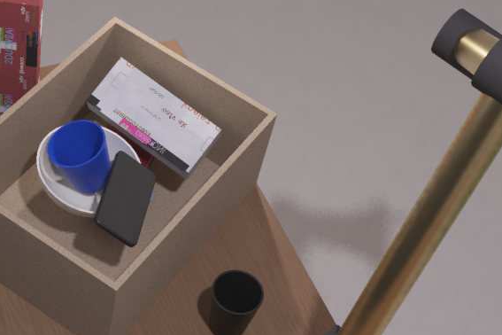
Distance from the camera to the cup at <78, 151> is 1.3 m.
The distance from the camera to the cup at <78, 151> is 1.3 m.
